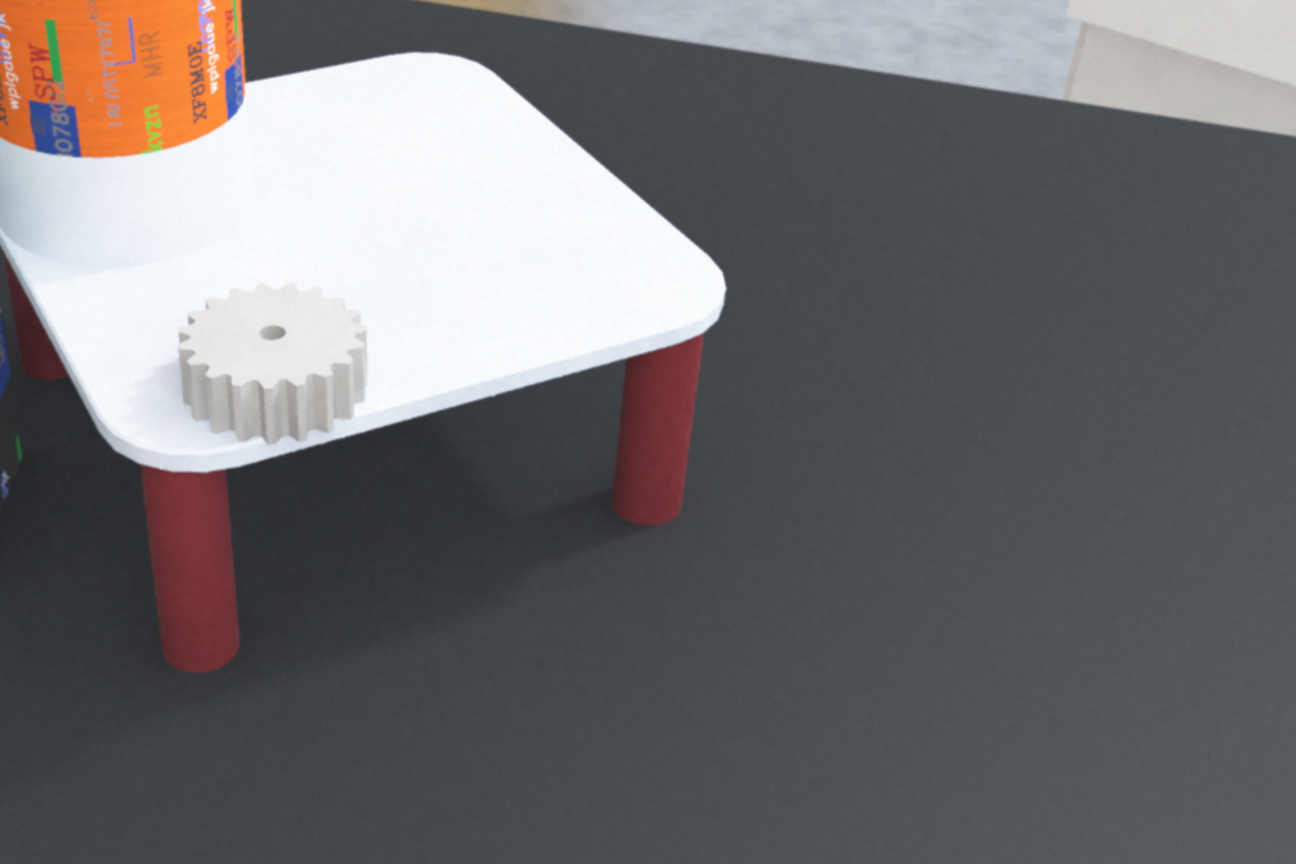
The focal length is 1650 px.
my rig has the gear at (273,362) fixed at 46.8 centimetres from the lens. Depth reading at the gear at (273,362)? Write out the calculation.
Depth = 46.8 cm (given)
There's nothing to calculate: the depth is 46.8 cm.
